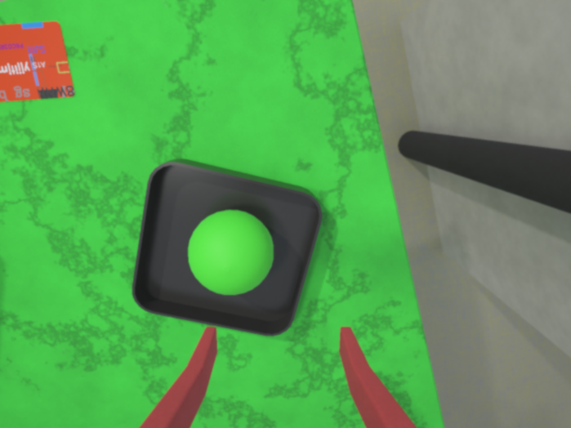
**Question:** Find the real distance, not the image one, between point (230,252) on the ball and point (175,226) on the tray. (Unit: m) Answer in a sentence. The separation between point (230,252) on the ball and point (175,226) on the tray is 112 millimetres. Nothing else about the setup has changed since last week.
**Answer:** As the crow flies, point (230,252) on the ball to point (175,226) on the tray is 0.112 meters.

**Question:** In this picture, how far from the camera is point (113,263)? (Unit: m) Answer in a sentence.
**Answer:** The distance from the camera to point (113,263) is 0.431 meters.

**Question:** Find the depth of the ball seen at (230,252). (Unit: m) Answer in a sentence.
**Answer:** The scene depth at the ball seen at (230,252) is 0.338 meters.

